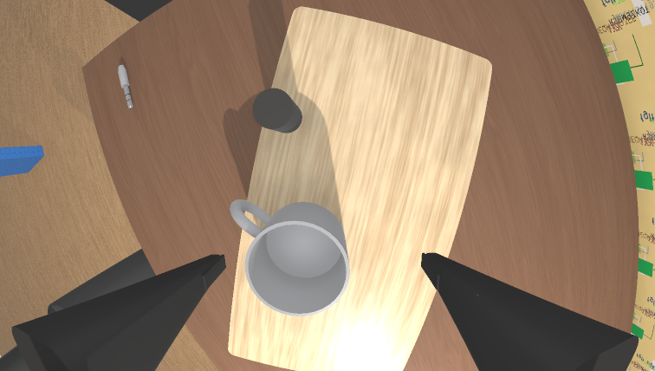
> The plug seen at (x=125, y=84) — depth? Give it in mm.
The camera is separated from the plug seen at (x=125, y=84) by 285 mm.
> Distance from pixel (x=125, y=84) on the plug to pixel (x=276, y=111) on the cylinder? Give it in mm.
Measured in 3D, the distance from pixel (x=276, y=111) on the cylinder to pixel (x=125, y=84) on the plug is 222 mm.
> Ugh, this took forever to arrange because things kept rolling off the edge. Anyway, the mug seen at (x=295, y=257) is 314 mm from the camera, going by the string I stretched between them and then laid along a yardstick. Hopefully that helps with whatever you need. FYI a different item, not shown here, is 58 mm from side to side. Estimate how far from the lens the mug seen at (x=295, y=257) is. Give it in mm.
The range from the camera to the mug seen at (x=295, y=257) is 314 mm.
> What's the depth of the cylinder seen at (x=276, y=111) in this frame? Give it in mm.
Along the camera's viewing axis, the cylinder seen at (x=276, y=111) is 223 mm out.
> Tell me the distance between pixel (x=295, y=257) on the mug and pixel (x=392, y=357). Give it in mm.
The vector from pixel (x=295, y=257) on the mug to pixel (x=392, y=357) has a length of 191 mm.
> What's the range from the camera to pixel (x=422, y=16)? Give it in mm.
Seen from the camera, pixel (x=422, y=16) lies at a depth of 281 mm.
